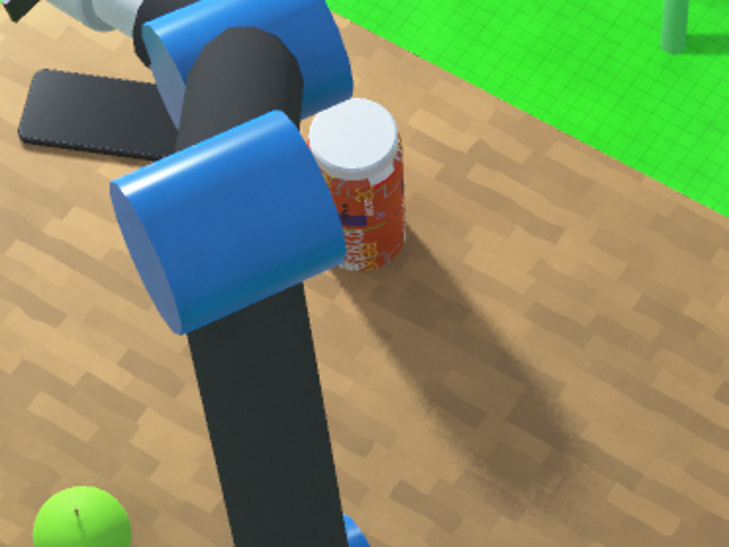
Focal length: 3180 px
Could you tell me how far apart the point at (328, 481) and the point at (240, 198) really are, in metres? It comes to 0.29m.
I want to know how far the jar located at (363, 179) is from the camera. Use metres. Roughly 2.3m.
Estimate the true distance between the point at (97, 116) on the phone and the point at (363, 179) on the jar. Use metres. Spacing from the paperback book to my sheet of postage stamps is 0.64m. I get 0.28m.
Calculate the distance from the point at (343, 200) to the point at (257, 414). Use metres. Close to 0.44m.
